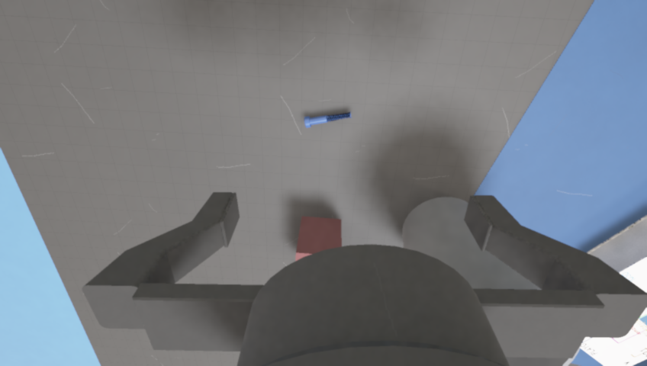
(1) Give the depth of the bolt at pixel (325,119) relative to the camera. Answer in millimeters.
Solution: 237
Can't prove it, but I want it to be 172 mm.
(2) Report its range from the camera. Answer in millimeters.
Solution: 237
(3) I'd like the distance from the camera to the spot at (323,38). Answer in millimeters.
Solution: 217
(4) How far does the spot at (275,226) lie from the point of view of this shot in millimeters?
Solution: 292
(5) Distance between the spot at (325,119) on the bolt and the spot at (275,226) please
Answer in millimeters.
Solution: 107
